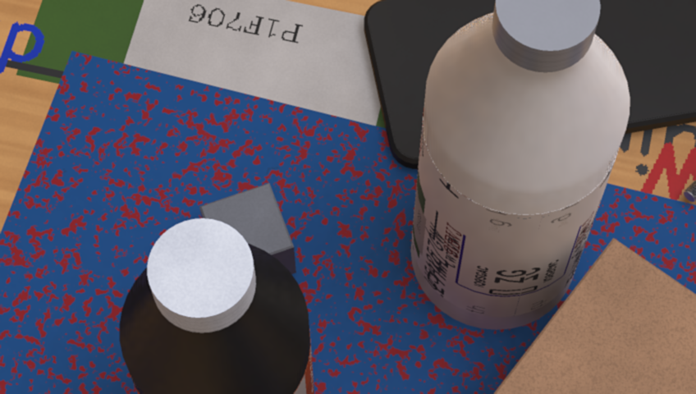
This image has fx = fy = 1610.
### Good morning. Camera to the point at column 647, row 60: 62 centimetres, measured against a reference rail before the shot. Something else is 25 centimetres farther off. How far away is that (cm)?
87 centimetres

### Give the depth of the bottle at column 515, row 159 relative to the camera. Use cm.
~46.4 centimetres

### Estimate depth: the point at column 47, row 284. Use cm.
~59.2 centimetres

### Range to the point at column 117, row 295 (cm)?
~59 centimetres

